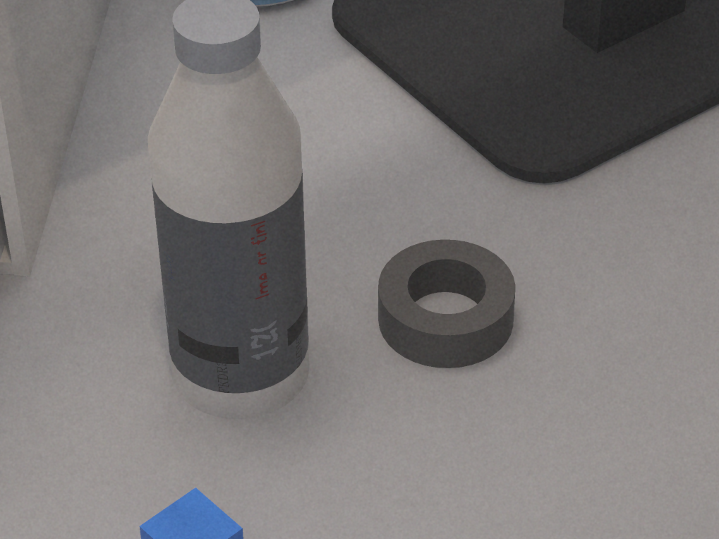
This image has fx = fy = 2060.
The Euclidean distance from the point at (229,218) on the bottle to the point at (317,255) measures 14.5 centimeters.
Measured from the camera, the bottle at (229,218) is 73.9 centimeters away.
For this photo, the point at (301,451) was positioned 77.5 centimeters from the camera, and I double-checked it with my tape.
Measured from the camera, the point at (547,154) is 88.2 centimeters away.
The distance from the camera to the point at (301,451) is 77.5 centimeters.
